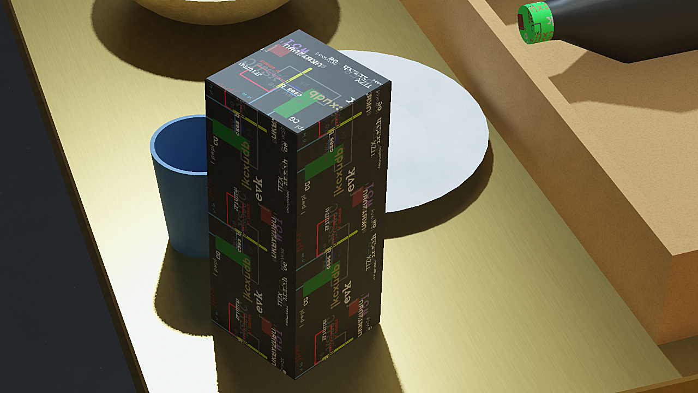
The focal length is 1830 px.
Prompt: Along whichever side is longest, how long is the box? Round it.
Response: 8 inches.

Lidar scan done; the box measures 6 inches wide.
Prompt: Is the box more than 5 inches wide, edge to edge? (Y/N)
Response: Y

